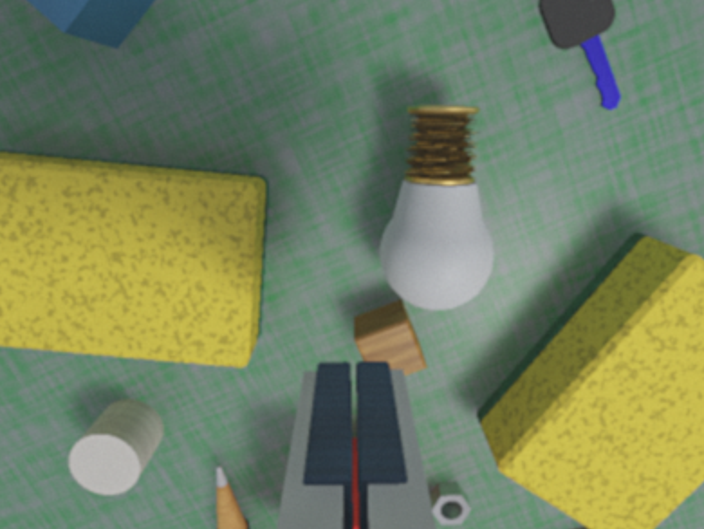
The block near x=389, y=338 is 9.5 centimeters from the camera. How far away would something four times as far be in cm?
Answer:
38 cm
